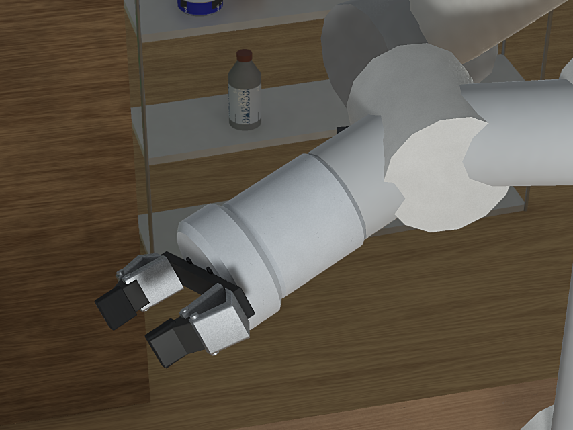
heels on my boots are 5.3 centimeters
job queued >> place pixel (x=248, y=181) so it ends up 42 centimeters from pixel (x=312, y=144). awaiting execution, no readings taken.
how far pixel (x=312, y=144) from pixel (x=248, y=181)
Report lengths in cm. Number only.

20.7

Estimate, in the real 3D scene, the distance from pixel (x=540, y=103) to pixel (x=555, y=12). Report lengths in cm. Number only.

314.9

